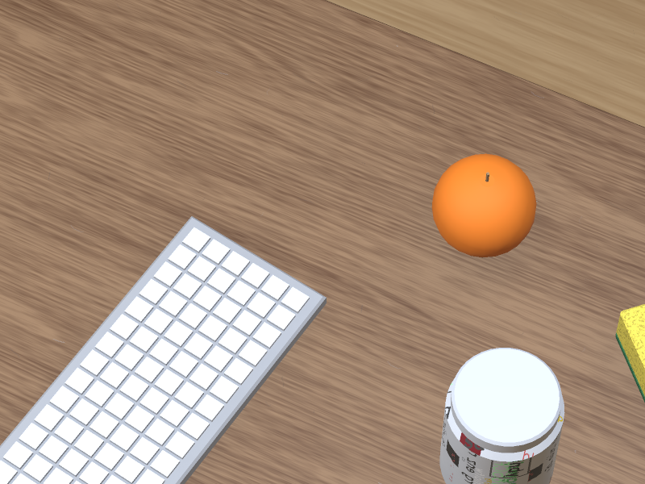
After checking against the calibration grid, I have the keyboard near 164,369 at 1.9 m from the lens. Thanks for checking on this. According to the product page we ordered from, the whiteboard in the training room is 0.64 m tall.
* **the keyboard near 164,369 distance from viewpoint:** 1.9 m
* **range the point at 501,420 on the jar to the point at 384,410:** 0.15 m
